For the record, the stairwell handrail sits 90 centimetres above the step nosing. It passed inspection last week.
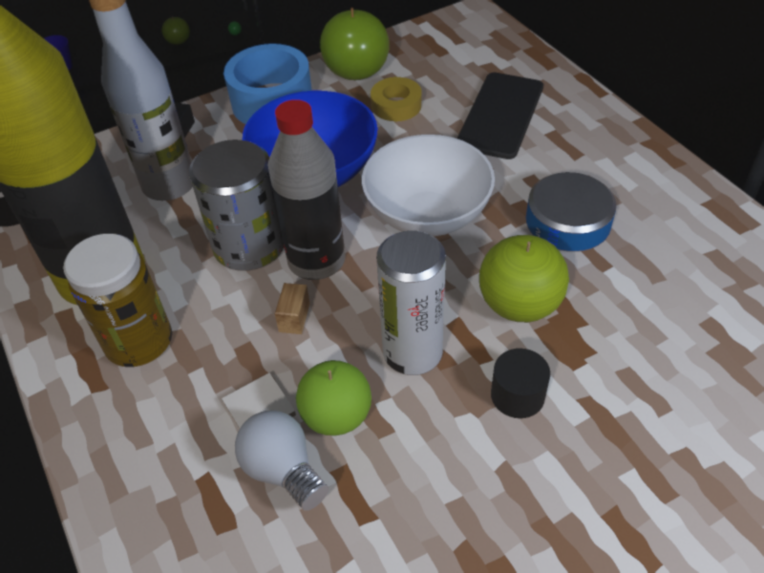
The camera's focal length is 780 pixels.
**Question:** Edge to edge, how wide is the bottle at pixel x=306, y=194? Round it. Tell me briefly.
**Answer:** The span of the bottle at pixel x=306, y=194 from edge to edge is 5 centimetres.

